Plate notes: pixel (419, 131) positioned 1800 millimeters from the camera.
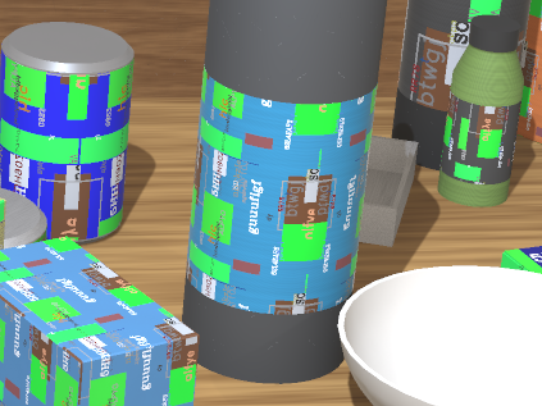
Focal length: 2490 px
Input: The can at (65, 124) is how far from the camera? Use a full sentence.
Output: The distance between the lens and the can at (65, 124) is 1587 millimeters.
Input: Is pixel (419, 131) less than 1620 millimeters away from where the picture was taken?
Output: No.
